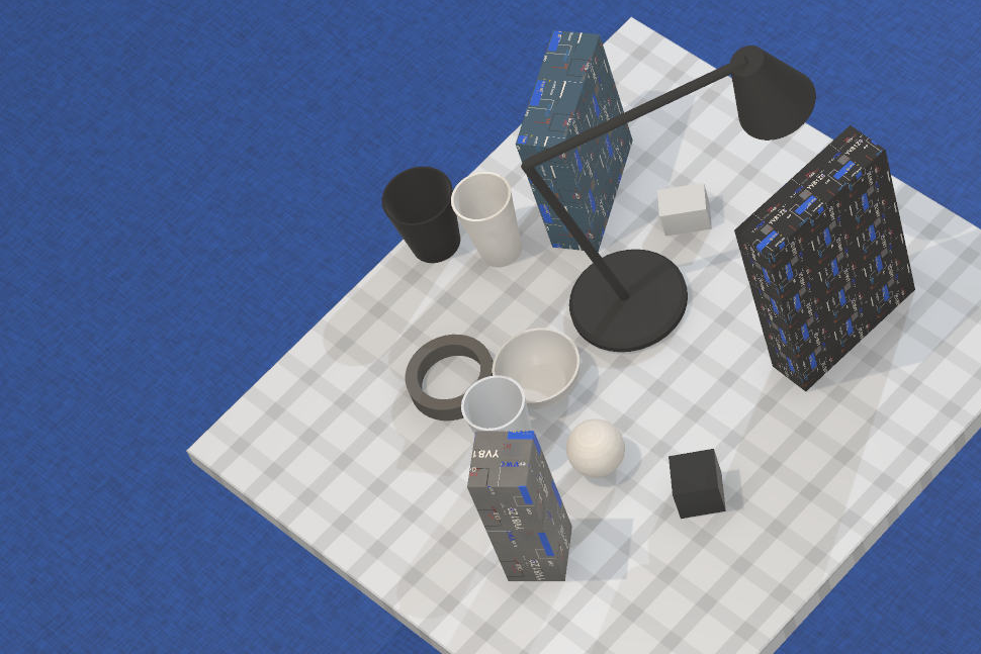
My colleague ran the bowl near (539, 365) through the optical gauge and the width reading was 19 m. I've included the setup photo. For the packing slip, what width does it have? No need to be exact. 19 m can't be right. It looks like about 0.1 m.
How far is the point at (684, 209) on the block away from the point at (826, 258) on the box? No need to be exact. 0.3 m.
